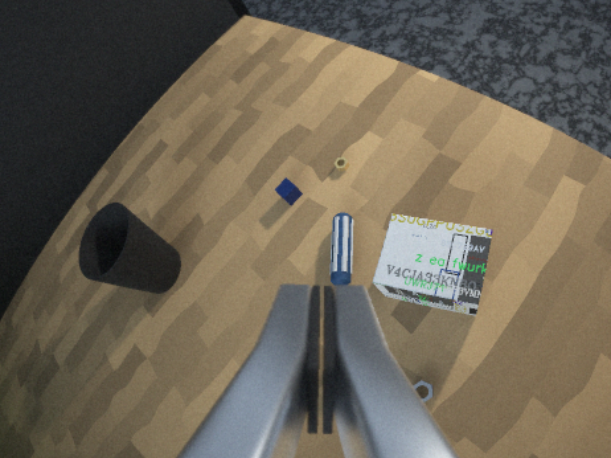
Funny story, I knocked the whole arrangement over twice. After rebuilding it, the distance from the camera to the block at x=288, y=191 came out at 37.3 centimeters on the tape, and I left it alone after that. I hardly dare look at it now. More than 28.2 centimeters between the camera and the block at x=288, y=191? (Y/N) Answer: Y
